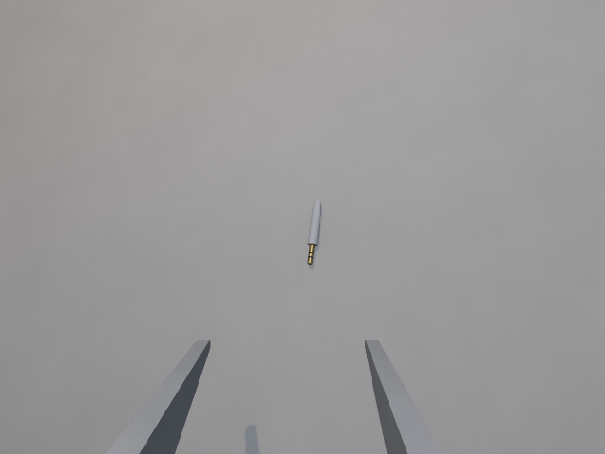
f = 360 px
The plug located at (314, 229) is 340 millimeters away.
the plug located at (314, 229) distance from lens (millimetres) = 340
